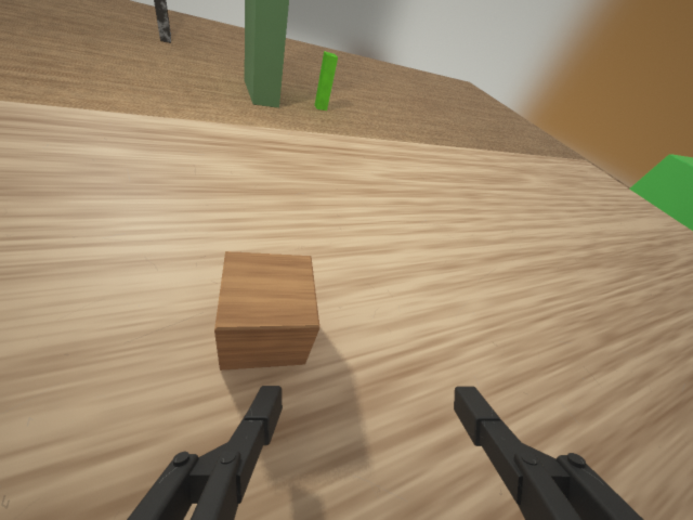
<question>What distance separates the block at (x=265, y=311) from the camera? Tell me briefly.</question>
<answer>5.7 inches, roughly.</answer>
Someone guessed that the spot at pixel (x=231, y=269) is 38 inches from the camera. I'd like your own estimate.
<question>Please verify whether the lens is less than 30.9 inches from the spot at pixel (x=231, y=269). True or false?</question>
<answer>true</answer>
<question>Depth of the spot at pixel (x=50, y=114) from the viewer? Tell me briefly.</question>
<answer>Depth: 11 inches.</answer>
